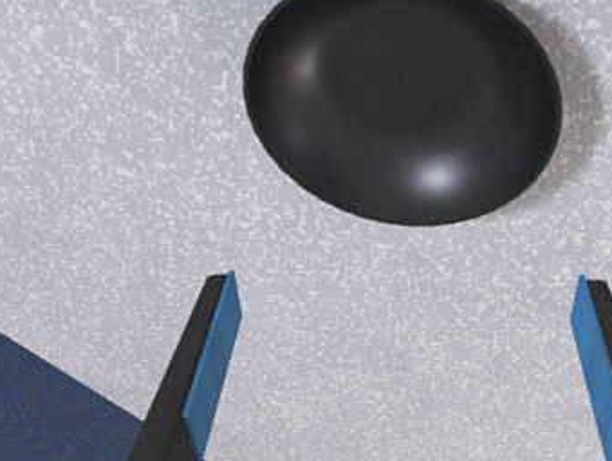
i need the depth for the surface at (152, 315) The depth is 67.8 cm.
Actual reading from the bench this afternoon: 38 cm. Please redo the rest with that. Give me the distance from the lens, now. It's 38 cm.
